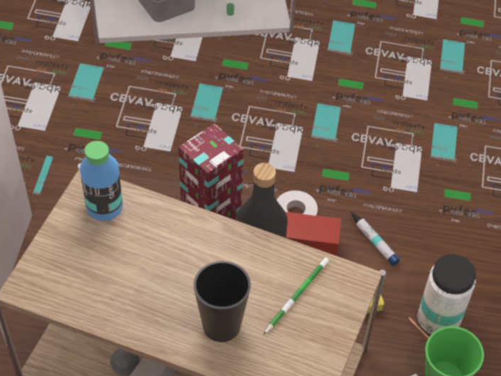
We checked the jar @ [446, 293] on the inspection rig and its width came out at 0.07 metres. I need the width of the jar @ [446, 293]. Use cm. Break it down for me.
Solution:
True size ≈ 7.0 cm (your figure)
There's nothing to calculate: the width is 7.0 cm.
